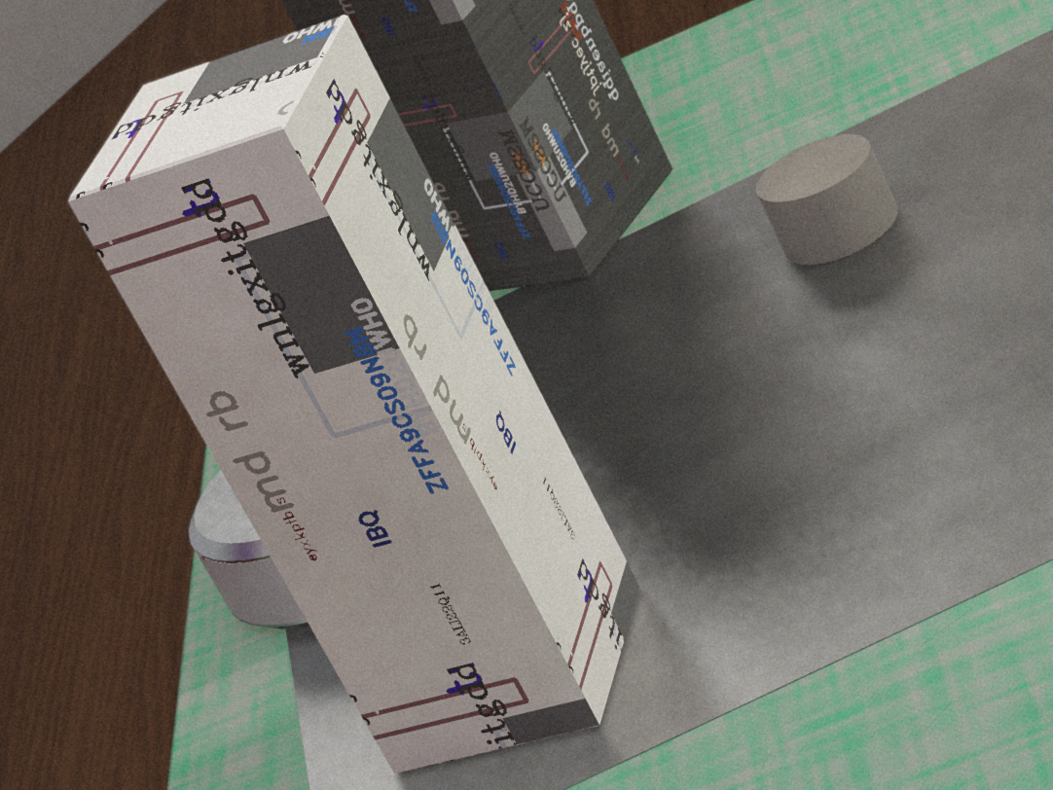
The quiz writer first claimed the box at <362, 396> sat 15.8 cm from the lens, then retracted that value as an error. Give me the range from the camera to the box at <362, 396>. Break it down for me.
Real size ~ 21.0 cm
Opposite edges: (188, 69), (531, 740)
Size in the image = sqrt((531 - 188)**2 + (740 - 69)**2) = 754 px
Focal length ~ 3140 px
Distance from the camera = focal length * real size / size in the image = 3140 * 21.0 / 754 = 87.5 cm
